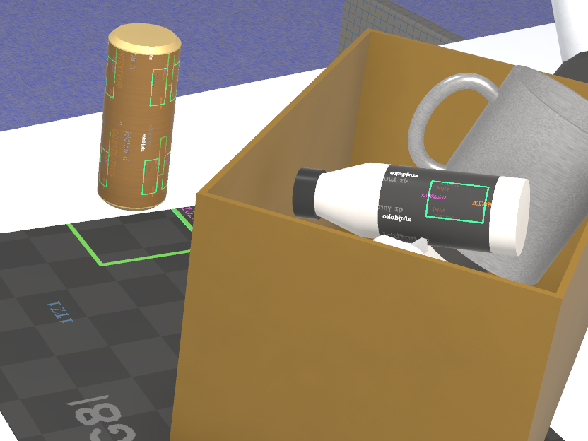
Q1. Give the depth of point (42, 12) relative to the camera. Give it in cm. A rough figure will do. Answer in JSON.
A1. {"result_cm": 333}

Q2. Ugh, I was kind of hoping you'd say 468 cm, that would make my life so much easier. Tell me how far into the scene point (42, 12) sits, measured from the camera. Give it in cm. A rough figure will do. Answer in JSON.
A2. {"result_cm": 333}

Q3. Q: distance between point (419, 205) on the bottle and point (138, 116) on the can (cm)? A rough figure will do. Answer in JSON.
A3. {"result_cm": 31}

